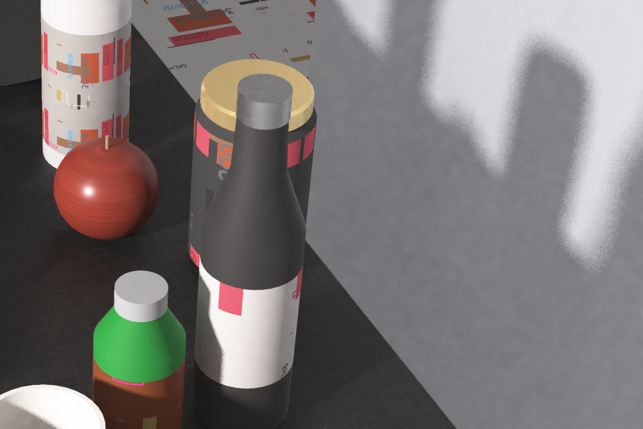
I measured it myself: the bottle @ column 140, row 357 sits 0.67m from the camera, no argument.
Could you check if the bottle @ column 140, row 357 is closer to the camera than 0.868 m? Yes.
